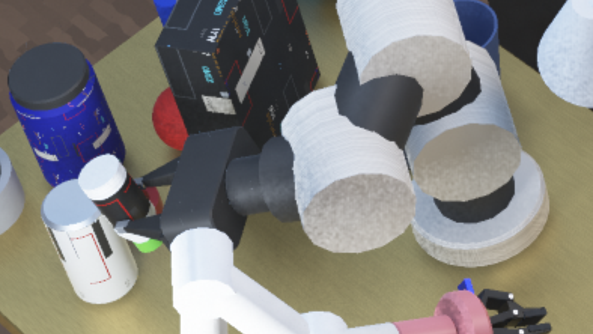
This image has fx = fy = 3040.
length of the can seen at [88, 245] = 0.13 meters
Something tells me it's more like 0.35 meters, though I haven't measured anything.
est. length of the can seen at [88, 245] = 0.13 meters
